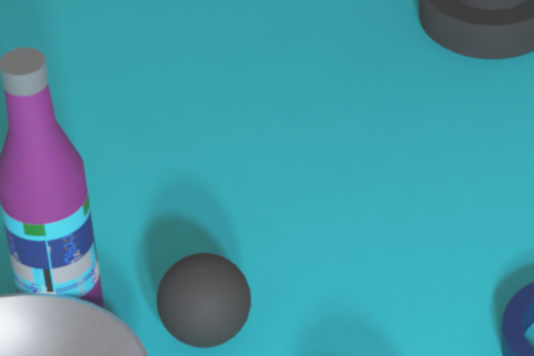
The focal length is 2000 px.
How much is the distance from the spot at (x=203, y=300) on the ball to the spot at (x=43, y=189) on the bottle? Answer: Somewhere around 0.4 ft.
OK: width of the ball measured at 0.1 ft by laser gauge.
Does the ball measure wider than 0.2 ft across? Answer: No.
